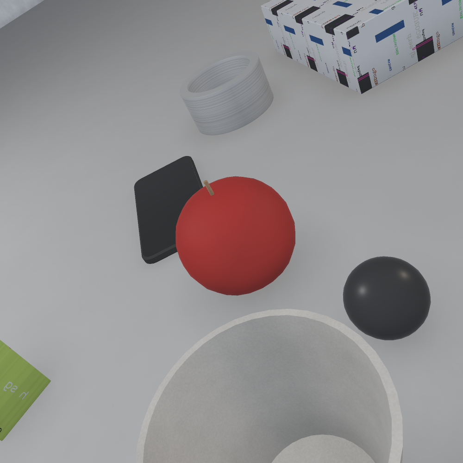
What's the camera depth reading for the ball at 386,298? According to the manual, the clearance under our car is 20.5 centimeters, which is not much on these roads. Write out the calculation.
True size ≈ 4.1 cm
Opposite edges: (343, 298), (430, 298)
Size in the image = 430 - 343 = 87 px
Focal length ≈ 450 px
Distance = focal length · true size / size in the image = 450 · 4.1 / 87 = 21.2 cm
